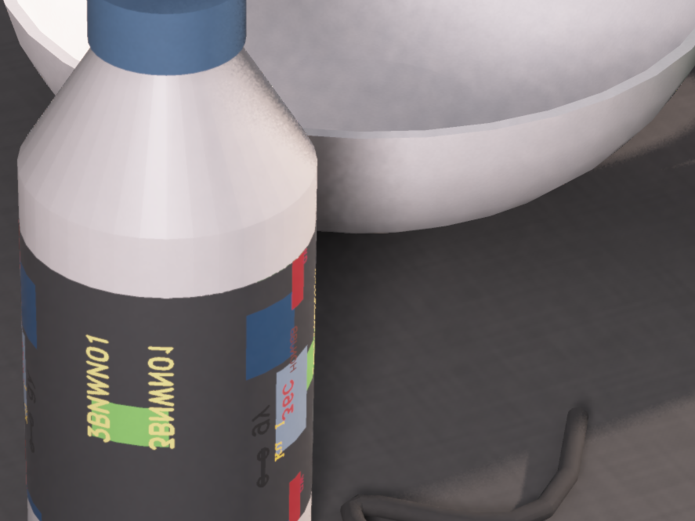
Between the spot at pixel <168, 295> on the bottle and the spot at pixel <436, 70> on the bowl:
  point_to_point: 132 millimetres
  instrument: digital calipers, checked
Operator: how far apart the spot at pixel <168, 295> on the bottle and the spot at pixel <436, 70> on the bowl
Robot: 132 millimetres.
